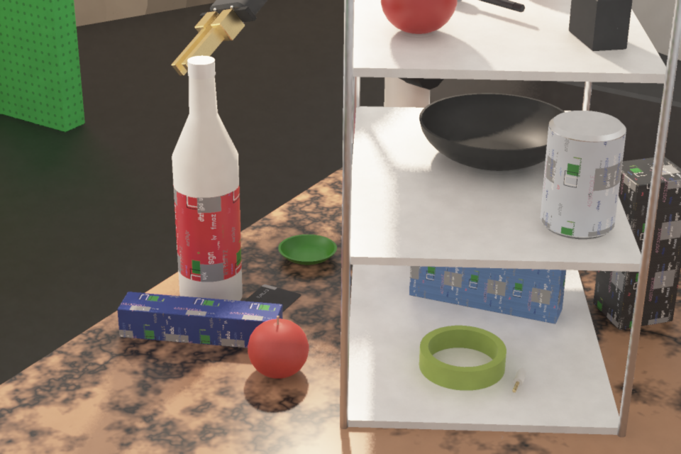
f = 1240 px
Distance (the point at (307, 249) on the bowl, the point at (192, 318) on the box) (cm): 26
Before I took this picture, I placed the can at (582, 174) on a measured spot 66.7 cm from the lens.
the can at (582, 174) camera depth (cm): 66.7
